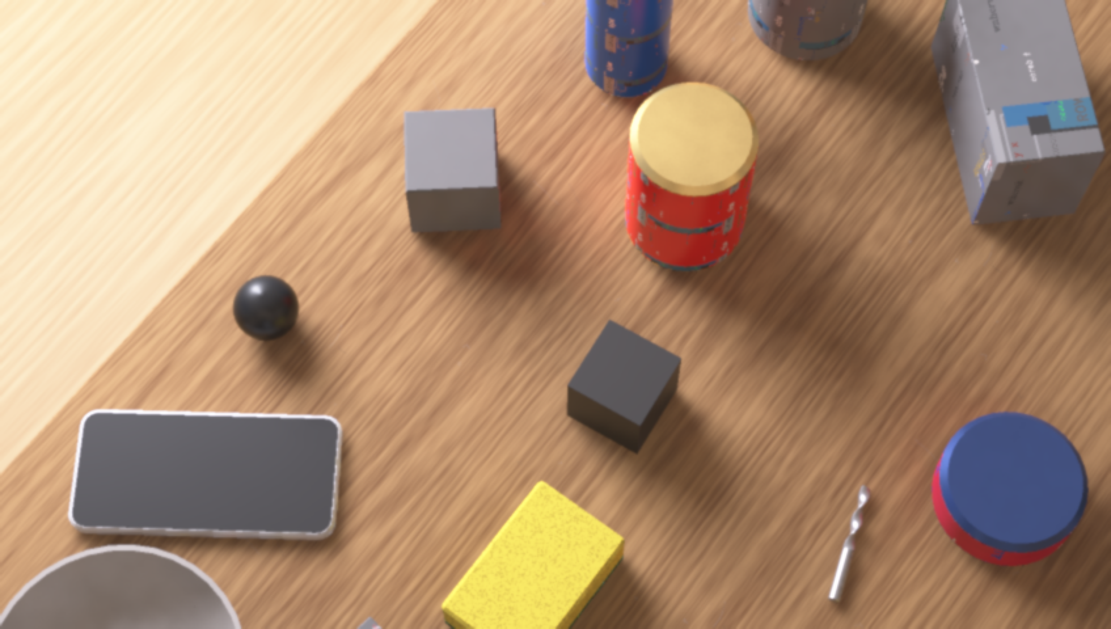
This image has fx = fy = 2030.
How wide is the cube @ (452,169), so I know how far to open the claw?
Approx. 0.06 metres
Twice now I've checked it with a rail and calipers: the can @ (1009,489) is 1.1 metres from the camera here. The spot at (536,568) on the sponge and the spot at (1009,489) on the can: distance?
Approx. 0.26 metres
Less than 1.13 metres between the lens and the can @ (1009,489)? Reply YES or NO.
YES
